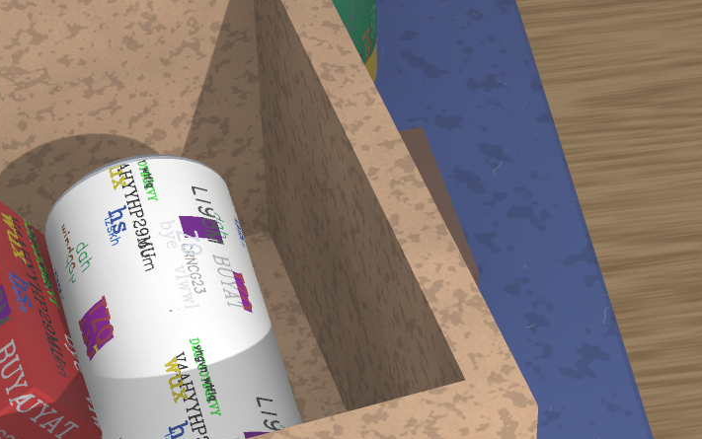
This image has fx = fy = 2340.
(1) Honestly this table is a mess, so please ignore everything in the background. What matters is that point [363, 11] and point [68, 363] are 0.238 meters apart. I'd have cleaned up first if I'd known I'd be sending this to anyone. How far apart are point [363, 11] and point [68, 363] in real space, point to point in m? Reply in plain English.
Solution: From what you told me, 0.238 meters.
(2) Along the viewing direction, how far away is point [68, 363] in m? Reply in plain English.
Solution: The depth is 0.783 meters.
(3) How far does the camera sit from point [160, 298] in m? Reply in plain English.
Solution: The depth is 0.773 meters.
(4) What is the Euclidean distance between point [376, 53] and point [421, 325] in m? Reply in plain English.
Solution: 0.301 meters
